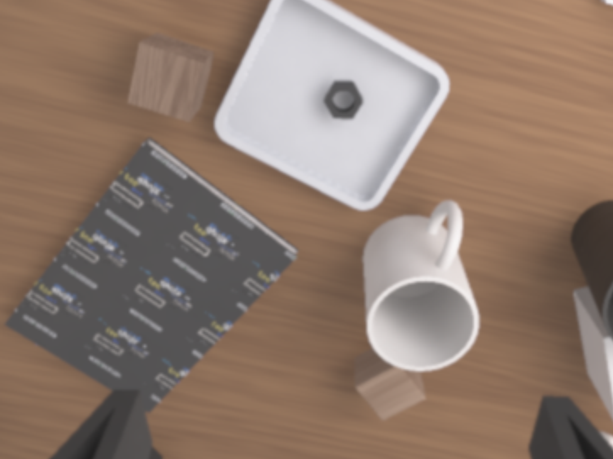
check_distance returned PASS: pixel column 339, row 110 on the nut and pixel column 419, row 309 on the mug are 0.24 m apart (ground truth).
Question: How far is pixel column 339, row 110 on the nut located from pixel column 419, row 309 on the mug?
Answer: 0.24 m

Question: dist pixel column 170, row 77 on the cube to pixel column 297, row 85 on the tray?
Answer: About 0.126 m

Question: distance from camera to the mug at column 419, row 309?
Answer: About 0.72 m

